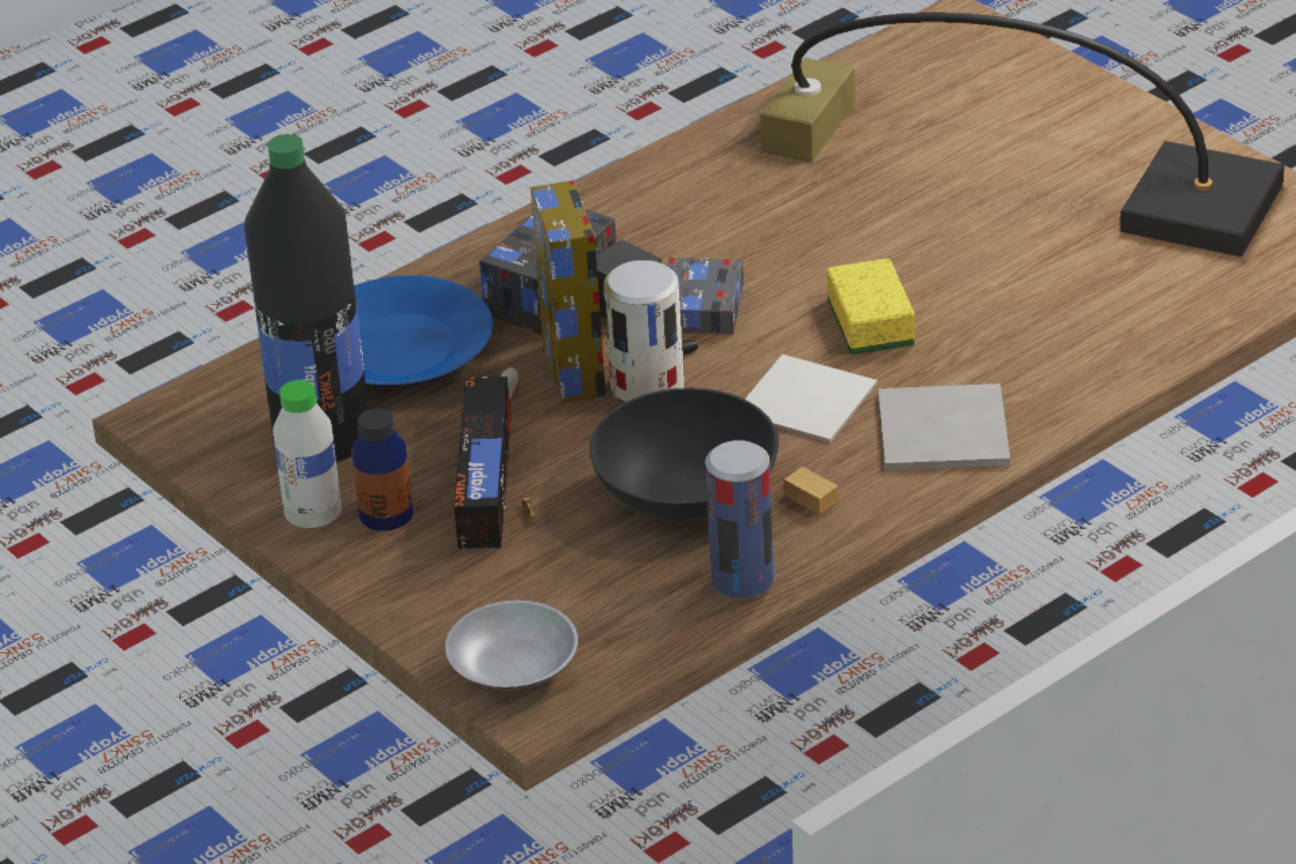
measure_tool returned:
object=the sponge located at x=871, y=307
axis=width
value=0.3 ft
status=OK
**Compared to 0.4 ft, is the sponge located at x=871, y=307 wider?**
No

